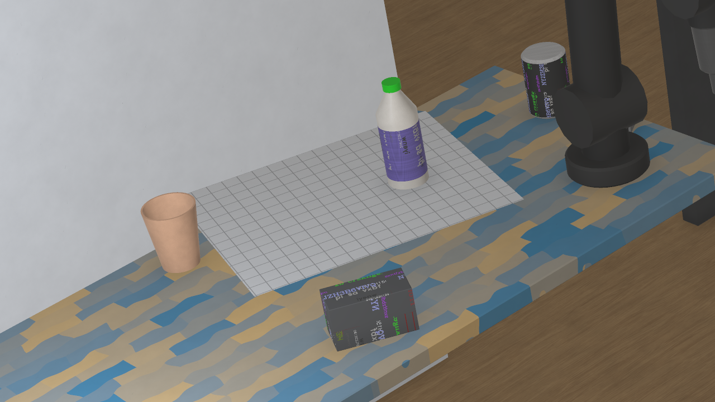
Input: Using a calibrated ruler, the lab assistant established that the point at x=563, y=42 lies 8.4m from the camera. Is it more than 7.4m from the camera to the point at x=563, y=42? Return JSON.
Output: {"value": true}
